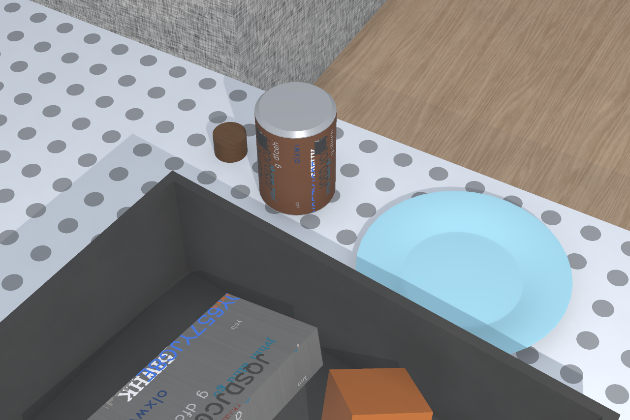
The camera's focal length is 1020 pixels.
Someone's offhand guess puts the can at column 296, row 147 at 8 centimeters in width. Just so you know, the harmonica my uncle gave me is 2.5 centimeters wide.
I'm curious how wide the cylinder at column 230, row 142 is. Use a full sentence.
The cylinder at column 230, row 142 has a width of 3.3 centimeters.
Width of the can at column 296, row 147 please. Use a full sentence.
The span of the can at column 296, row 147 from edge to edge is 7.2 centimeters.
